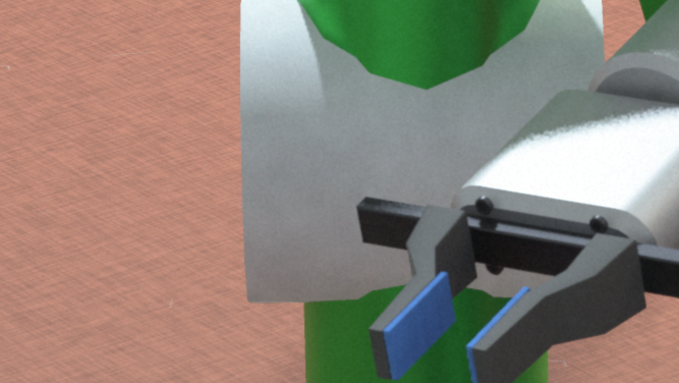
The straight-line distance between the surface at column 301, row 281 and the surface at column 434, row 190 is 5cm.
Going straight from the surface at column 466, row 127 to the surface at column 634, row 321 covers 28cm.
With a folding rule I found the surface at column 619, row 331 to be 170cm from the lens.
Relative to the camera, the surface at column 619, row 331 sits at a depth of 170cm.
